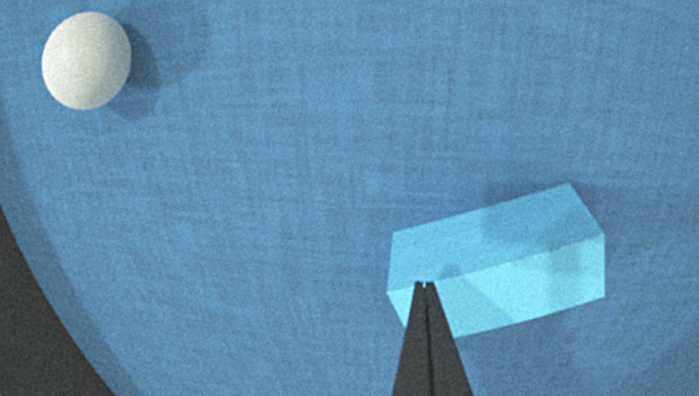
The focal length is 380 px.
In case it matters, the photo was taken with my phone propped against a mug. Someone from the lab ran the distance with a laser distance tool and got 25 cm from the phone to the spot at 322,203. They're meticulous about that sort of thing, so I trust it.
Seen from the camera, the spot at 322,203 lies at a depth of 25 cm.
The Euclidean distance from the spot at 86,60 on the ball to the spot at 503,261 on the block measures 25 cm.
